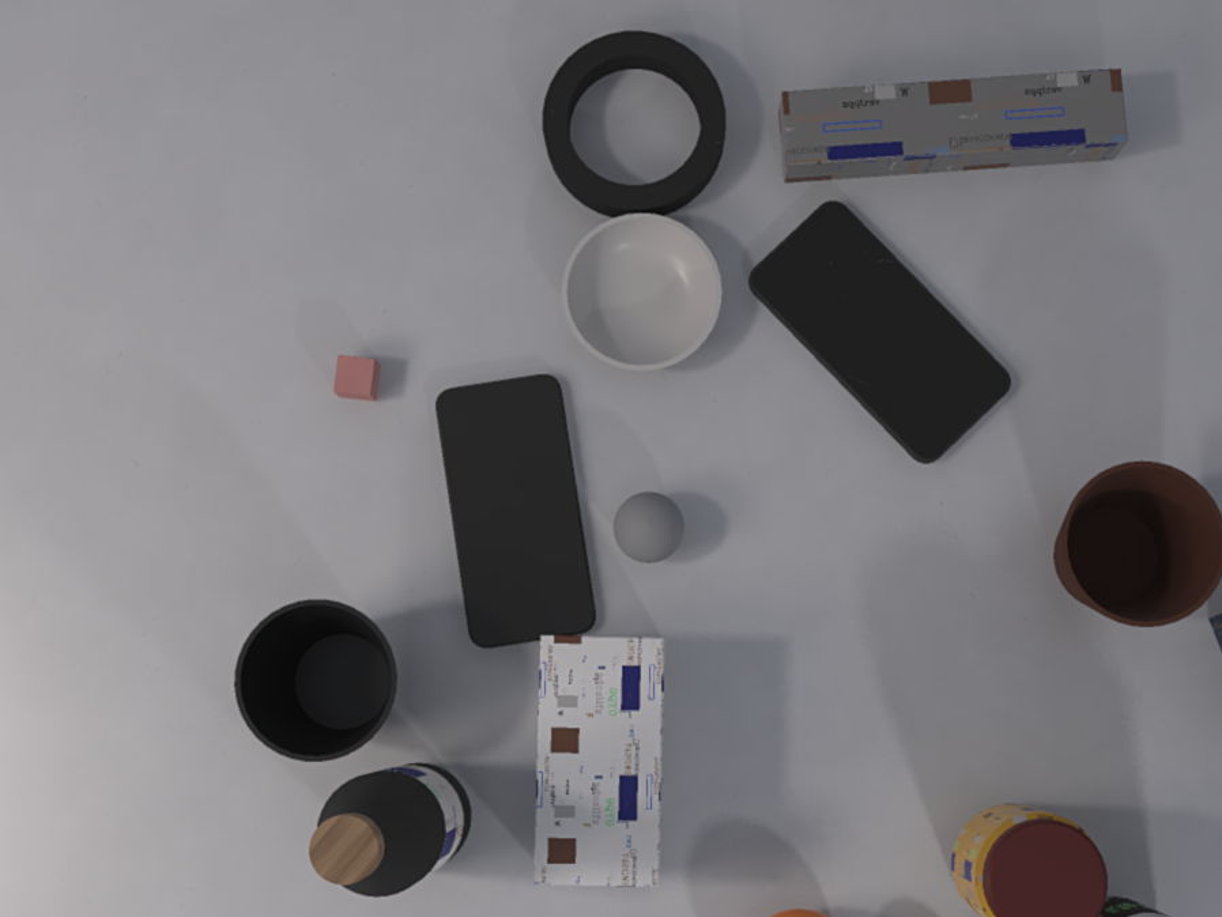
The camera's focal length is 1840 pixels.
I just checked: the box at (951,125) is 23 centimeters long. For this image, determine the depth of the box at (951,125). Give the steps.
Real size ≈ 23.0 cm (as stated)
Edge pixels: (780, 137), (1124, 113)
Apparent size = √((1124 - 780)² + (137 - 113)²) = 345 px
Depth = focal length × real size / apparent size = 1840 × 23.0 / 345 = 122.7 cm
